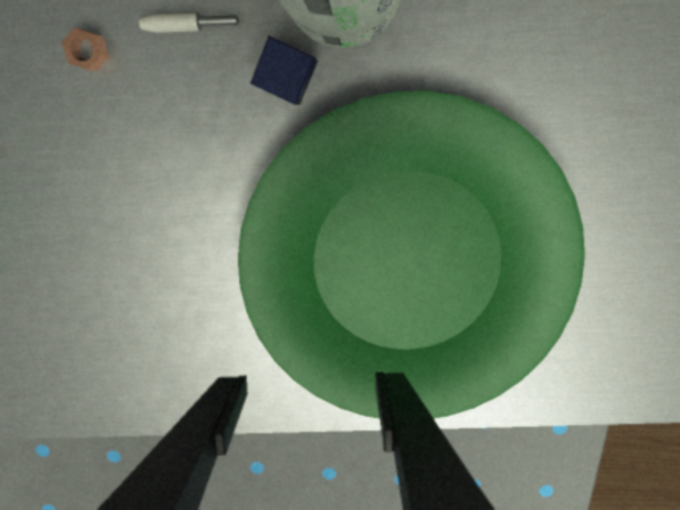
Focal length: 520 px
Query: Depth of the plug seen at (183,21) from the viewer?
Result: 233 millimetres
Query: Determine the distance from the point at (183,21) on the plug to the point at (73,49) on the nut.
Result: 54 millimetres
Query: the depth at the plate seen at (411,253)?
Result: 264 millimetres
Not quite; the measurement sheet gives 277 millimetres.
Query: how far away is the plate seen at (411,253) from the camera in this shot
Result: 277 millimetres
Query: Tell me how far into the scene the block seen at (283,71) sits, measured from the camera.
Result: 236 millimetres
